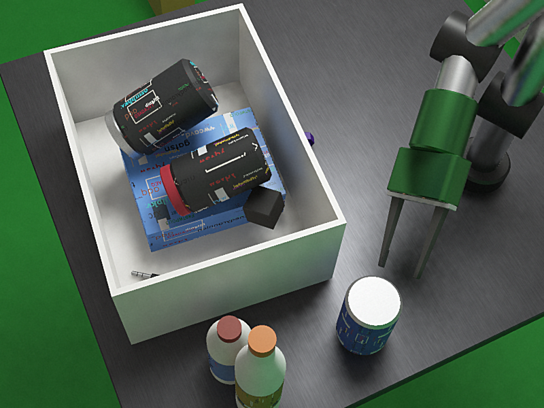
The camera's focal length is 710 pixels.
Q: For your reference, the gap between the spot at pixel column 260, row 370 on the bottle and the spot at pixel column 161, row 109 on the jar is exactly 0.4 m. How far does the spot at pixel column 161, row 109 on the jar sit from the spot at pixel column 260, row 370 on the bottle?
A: 0.4 m
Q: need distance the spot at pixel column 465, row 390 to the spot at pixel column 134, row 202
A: 1.271 m
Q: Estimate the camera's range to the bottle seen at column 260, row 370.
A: 0.823 m
